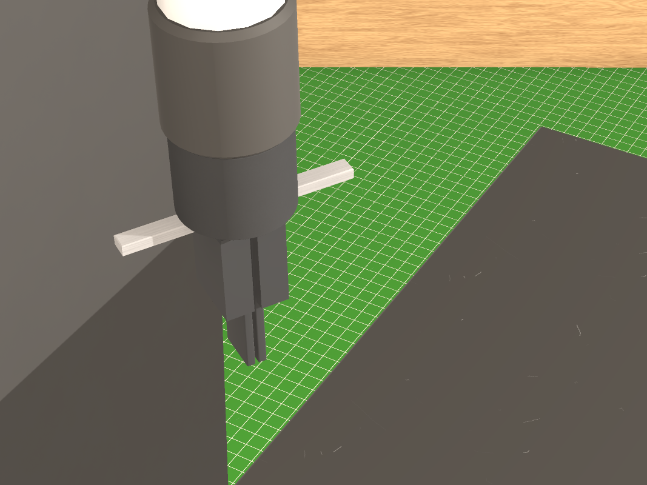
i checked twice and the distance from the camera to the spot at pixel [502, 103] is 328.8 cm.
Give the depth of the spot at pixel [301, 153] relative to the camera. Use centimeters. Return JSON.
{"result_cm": 313.7}
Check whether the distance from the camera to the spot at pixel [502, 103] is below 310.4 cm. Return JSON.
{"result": false}
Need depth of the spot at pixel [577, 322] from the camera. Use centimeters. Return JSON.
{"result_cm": 123.6}
